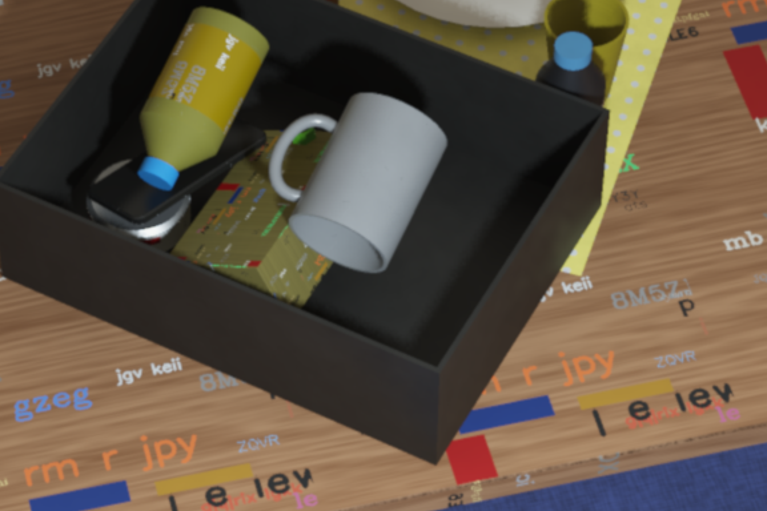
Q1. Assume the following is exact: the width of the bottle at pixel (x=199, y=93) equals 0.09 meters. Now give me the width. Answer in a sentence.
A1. Measured across, the bottle at pixel (x=199, y=93) comes to 0.09 meters.

